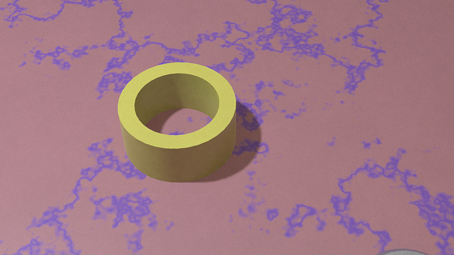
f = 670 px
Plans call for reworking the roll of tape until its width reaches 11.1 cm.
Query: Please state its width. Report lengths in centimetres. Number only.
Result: 10.1
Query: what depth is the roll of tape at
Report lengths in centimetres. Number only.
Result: 64.1
